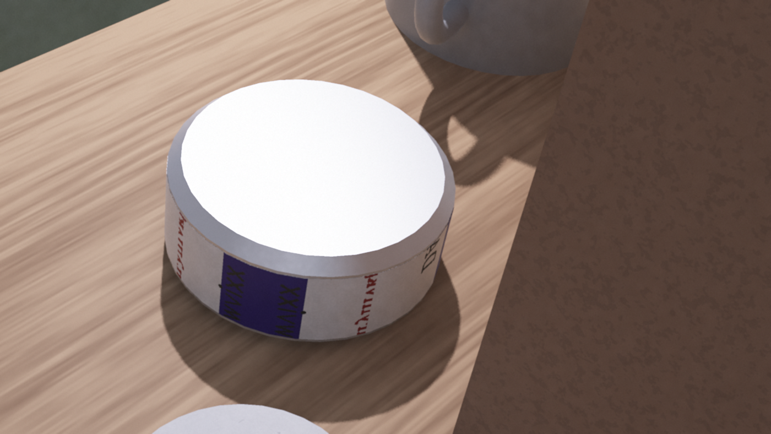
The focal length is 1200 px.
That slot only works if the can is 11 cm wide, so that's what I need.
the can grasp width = 8.1 cm
